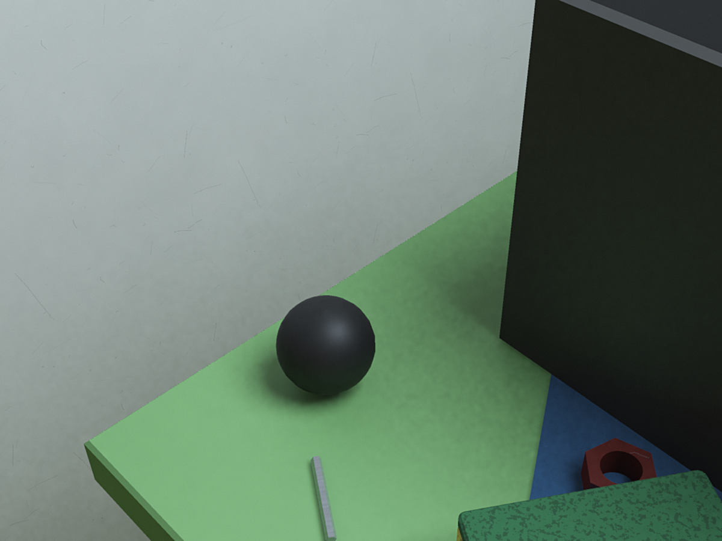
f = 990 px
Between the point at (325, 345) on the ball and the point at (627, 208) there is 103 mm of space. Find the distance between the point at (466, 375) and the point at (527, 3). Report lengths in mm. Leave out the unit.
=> 515
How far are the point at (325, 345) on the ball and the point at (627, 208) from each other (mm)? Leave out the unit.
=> 103
